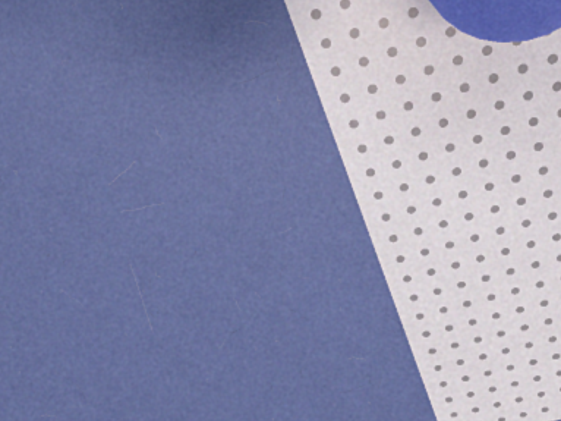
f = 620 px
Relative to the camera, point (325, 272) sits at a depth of 27 cm.
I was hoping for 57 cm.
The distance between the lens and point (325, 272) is 27 cm.
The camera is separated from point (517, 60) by 22 cm.
